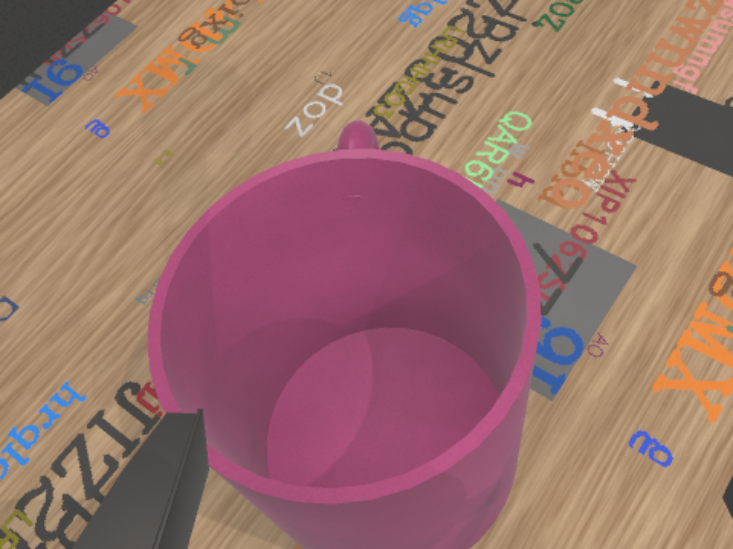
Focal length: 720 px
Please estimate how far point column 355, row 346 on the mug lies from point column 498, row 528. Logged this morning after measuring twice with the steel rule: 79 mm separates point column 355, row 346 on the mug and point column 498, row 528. 79 mm.
